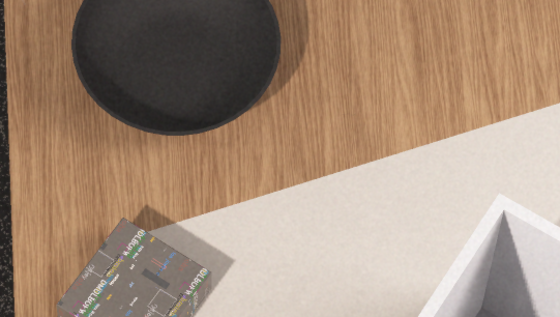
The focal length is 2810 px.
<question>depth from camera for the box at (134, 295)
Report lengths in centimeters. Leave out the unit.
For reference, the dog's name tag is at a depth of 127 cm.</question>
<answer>198</answer>
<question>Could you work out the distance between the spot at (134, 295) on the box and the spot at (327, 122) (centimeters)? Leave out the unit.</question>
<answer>21</answer>
